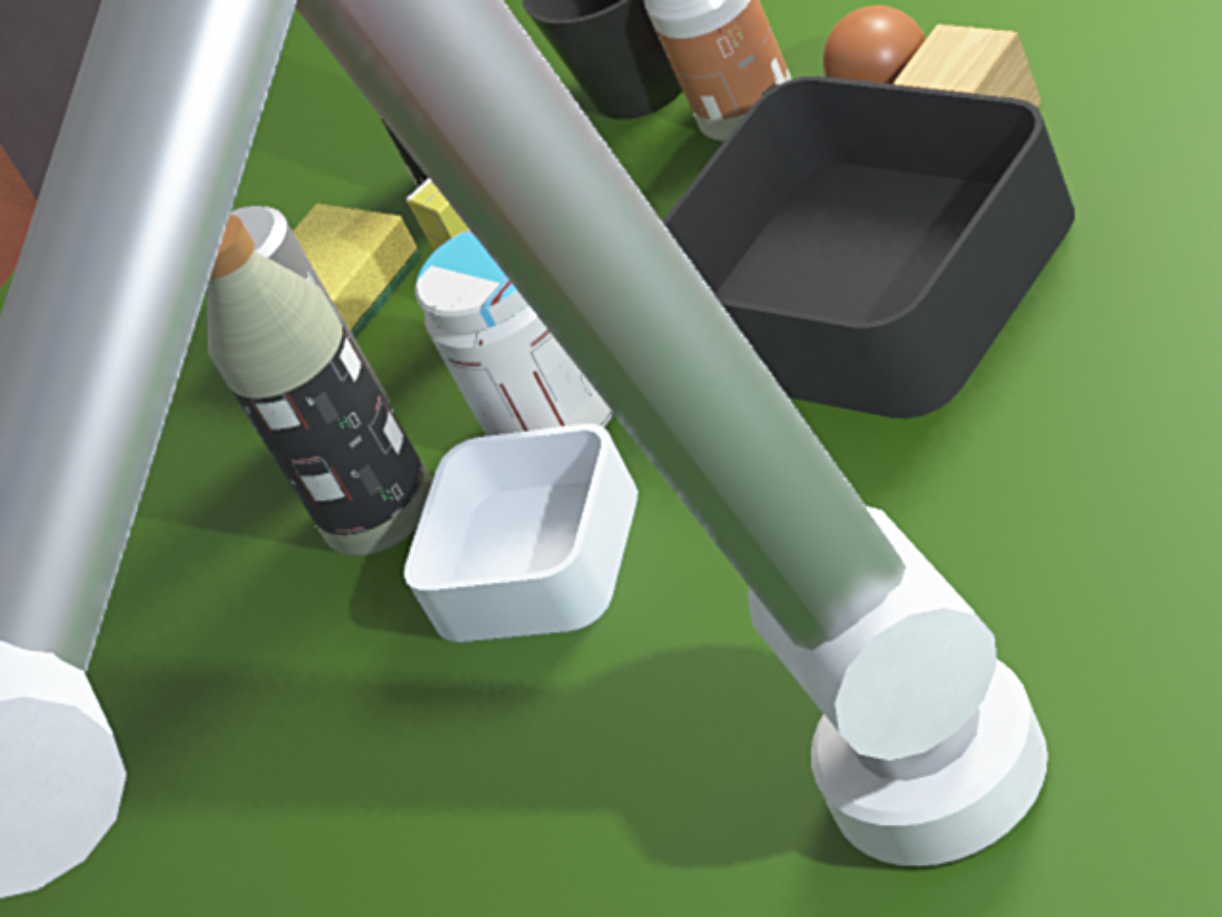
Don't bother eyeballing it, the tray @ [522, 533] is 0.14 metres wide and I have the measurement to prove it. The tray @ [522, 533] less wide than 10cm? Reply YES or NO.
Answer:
NO.
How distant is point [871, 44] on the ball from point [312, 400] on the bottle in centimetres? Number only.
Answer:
49
